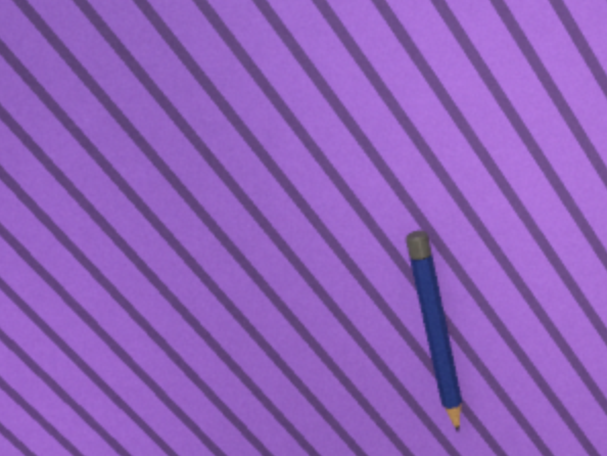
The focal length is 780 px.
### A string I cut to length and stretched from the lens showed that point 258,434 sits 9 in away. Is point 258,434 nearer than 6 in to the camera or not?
No

